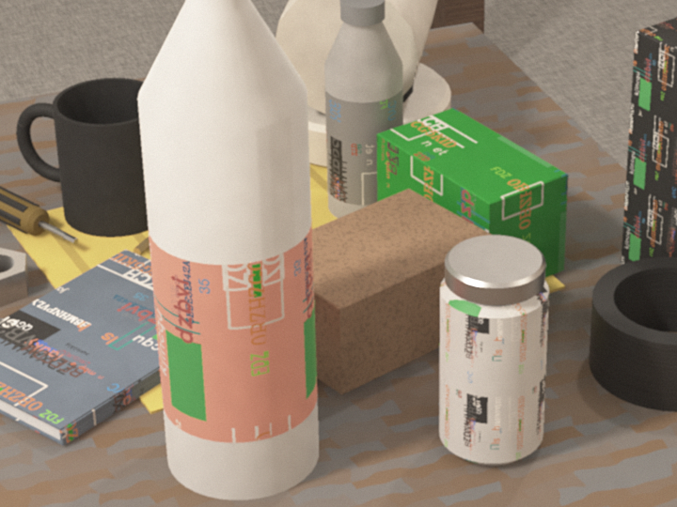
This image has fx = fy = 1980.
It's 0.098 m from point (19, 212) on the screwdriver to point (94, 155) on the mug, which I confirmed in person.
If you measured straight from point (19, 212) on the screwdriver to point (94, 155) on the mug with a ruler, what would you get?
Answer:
0.098 m
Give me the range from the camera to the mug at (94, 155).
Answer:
1.811 m
